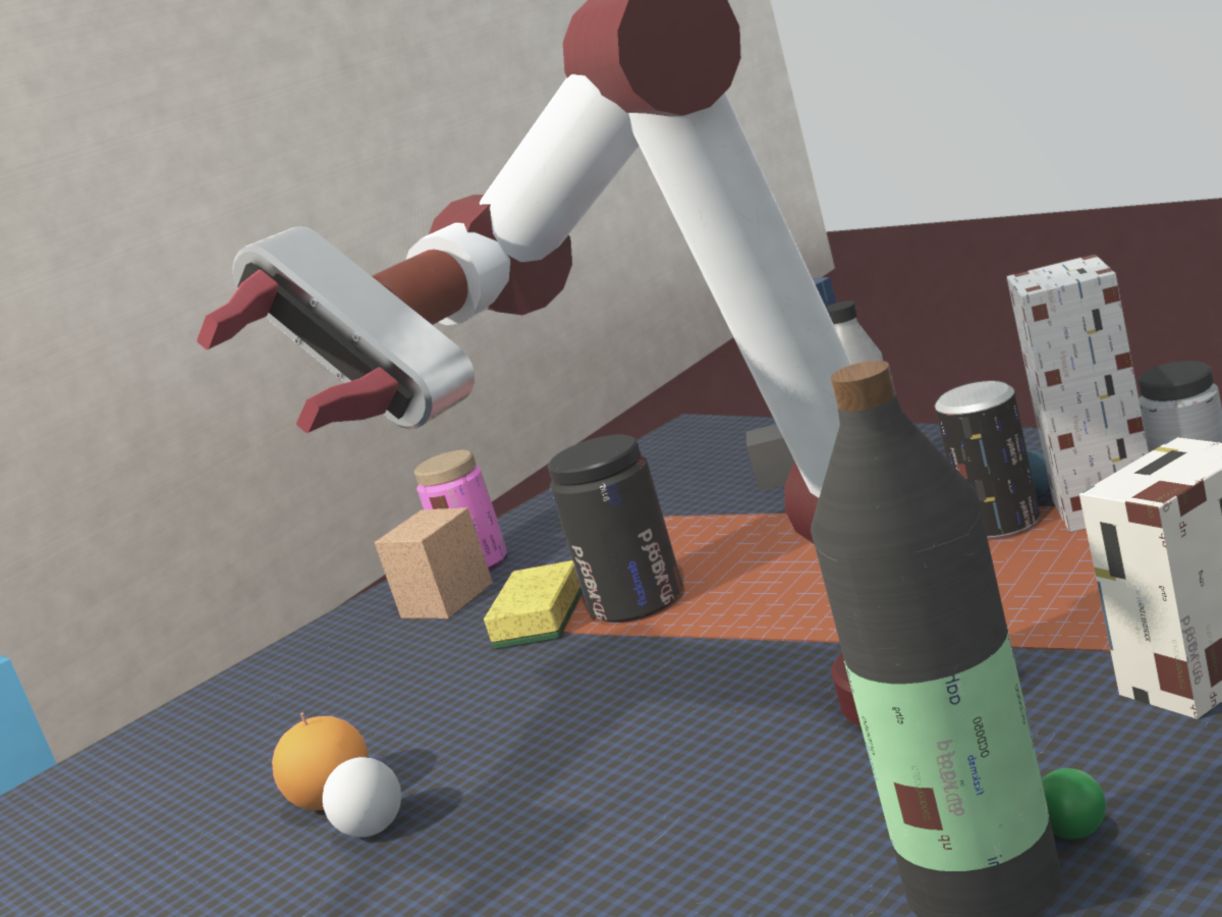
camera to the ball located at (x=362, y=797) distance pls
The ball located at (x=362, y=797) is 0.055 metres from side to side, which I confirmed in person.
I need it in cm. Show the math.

Real size ≈ 5.5 cm (given)
Endpoints: (334, 825), (389, 769)
Size in the image = √((389 − 334)² + (825 − 769)²) = 78 px
Focal length ≈ 1500 px
Distance = focal length × real size / size in the image = 1500 × 5.5 / 78 = 105.8 cm
